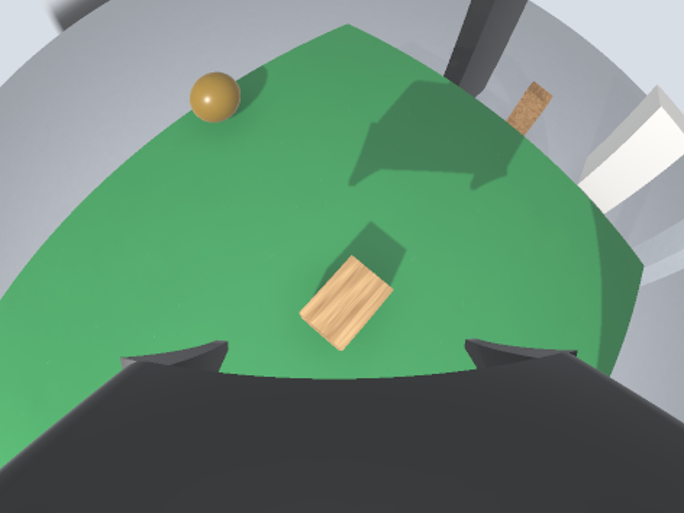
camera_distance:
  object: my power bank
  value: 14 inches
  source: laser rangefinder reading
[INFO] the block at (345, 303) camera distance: 8.5 inches
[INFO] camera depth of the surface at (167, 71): 60.3 inches
